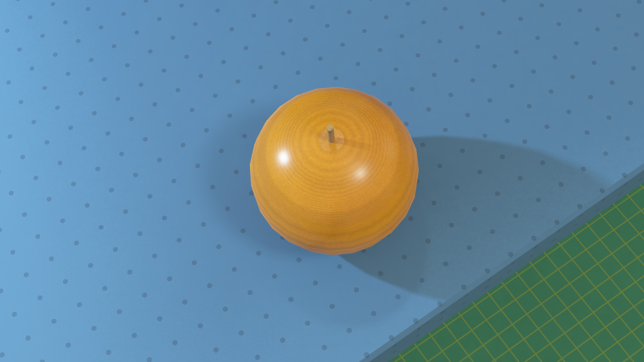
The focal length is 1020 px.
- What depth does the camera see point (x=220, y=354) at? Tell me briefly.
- The depth is 398mm.
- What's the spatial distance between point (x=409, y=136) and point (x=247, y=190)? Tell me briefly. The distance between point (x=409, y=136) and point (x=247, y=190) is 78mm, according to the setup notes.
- That's given as 78mm.
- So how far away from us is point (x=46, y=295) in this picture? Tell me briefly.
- That's 410mm.
